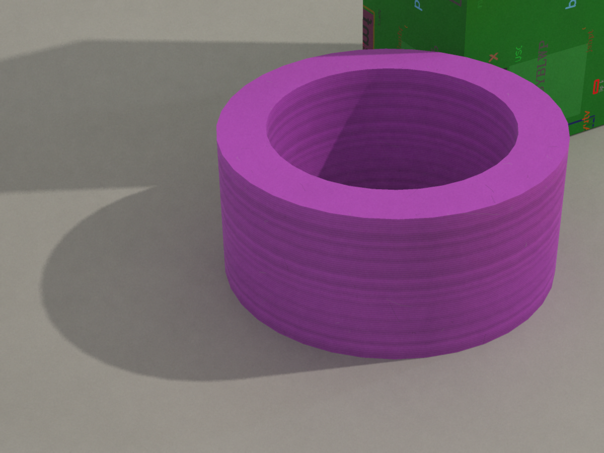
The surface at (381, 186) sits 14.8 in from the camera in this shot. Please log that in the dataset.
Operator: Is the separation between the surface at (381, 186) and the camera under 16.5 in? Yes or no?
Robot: Yes
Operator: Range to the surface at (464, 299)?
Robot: 12 in
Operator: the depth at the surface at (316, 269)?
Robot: 11.9 in
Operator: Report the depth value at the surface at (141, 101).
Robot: 16.9 in
